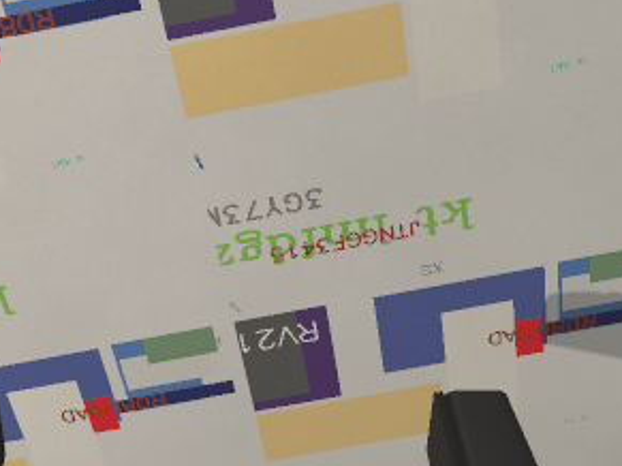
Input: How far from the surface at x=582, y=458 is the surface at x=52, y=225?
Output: 0.105 metres.
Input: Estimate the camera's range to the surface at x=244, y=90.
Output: 0.149 metres.
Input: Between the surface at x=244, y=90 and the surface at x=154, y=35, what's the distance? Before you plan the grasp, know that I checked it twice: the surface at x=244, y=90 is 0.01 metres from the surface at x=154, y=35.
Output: 0.01 metres.
